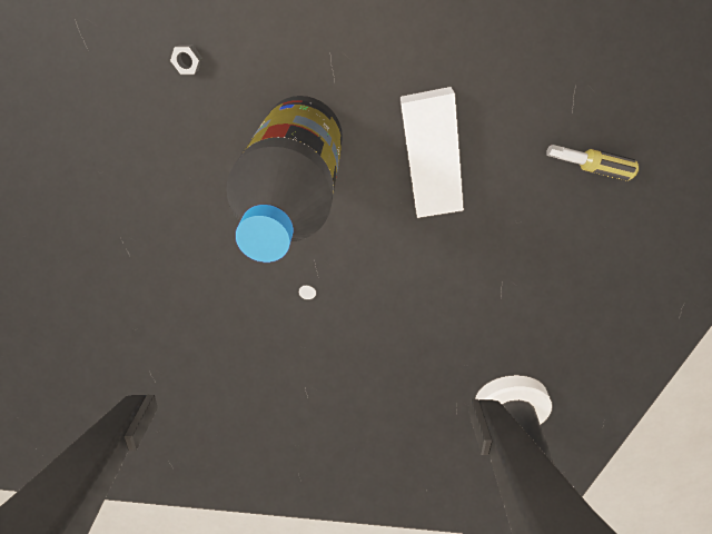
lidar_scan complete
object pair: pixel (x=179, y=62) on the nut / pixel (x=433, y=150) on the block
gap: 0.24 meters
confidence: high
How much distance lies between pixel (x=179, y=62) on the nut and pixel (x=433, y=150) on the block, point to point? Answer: 0.24 meters
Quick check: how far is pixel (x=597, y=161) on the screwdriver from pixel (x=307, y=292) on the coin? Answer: approximately 0.337 meters
